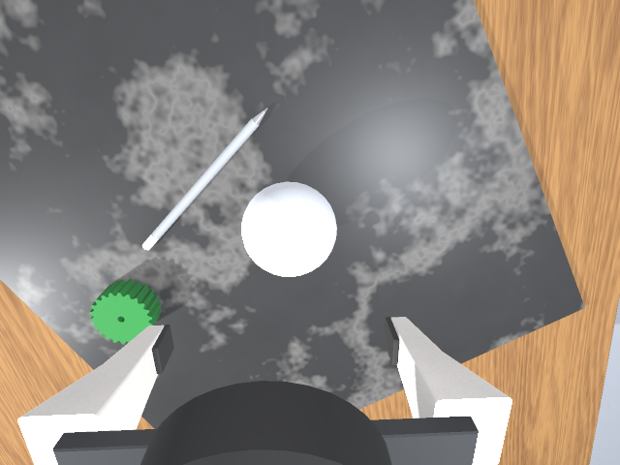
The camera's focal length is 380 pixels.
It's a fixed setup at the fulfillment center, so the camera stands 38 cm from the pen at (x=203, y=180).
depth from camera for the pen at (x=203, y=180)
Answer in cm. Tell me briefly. The stated value is 38 cm.
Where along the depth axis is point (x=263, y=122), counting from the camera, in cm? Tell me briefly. That's 37 cm.
